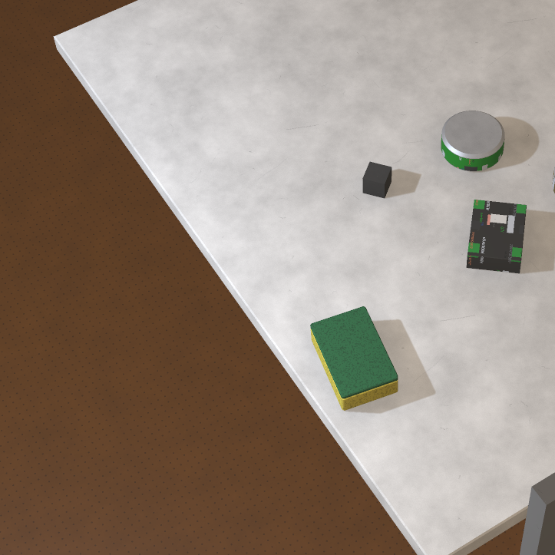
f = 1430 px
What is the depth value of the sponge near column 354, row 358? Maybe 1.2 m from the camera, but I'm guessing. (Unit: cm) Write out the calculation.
Physical size ≈ 11.6 cm
Edges: (336, 316), (373, 400)
Size in the image = √((373 - 336)² + (400 - 316)²) = 92 px
Distance from the camera = focal length × physical size / size in the image = 1430 × 11.6 / 92 = 180.3 cm
